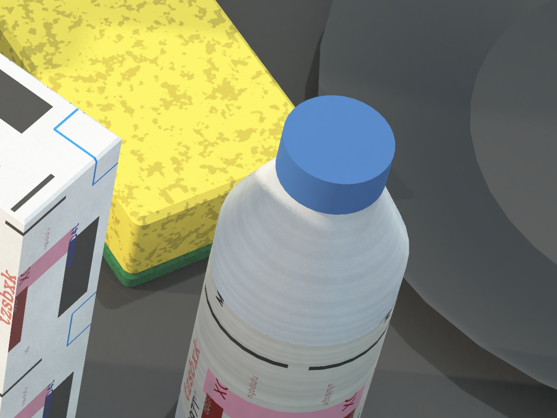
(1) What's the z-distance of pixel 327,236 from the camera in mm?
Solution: 758
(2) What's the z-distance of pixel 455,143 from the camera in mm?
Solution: 933
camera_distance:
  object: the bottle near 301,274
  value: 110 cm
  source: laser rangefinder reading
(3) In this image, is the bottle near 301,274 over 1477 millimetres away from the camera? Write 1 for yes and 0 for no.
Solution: 0
